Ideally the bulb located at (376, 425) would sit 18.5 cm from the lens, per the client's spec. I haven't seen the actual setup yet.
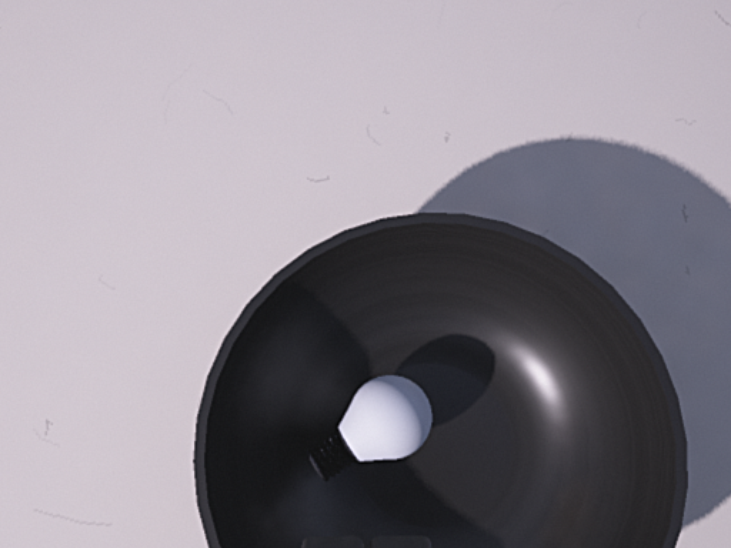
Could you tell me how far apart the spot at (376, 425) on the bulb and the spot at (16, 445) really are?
The distance is about 12.5 cm.

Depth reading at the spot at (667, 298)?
Maybe 25.7 cm.

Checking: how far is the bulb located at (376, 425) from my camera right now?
Estimated at 22.4 cm.

